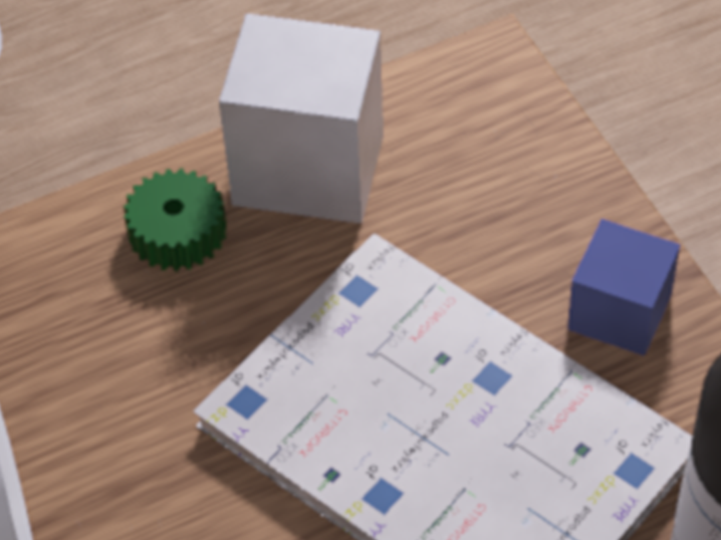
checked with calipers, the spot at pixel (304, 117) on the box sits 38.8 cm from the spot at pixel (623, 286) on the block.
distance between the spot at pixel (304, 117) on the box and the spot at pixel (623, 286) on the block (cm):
38.8
